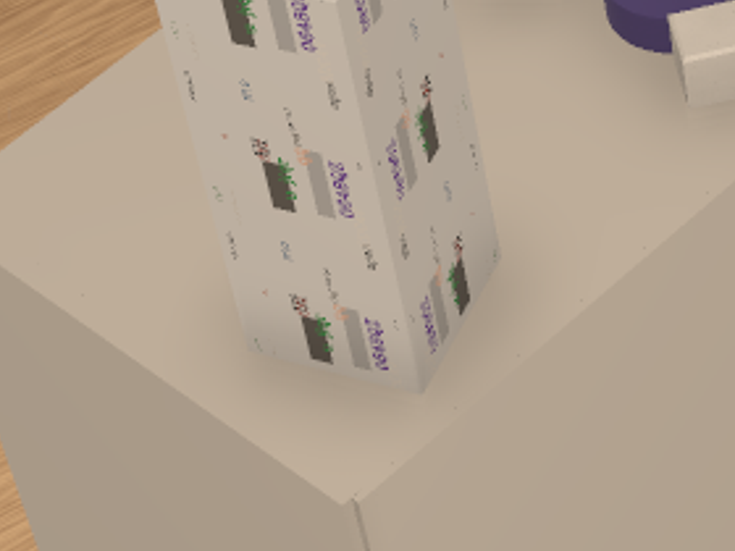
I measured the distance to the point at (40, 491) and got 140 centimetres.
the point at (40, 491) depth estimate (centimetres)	140
